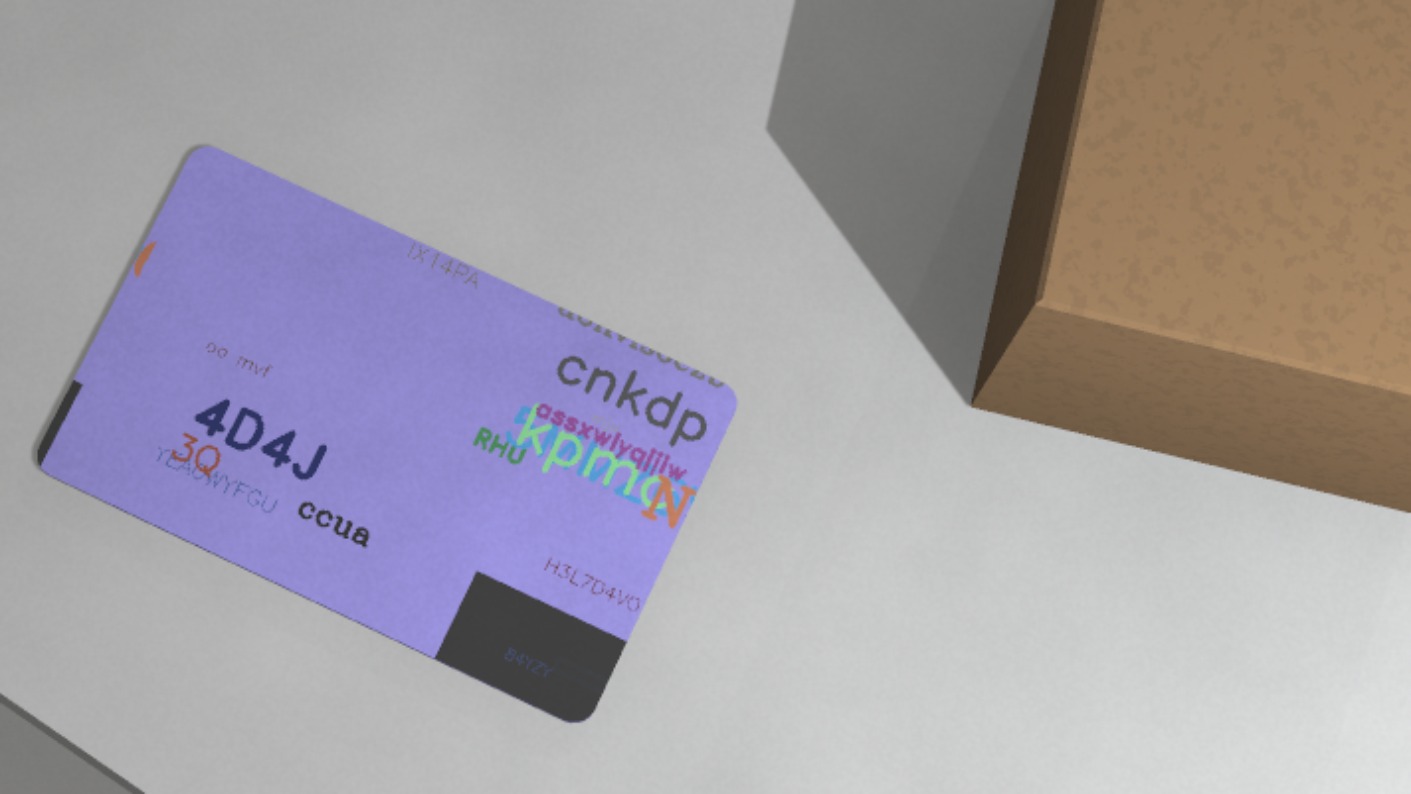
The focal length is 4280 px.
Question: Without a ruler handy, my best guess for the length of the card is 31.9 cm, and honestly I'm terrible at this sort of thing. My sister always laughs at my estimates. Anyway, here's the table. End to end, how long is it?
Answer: 8.6 cm

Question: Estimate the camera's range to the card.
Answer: 60.3 cm

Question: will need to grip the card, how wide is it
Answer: 5.4 cm

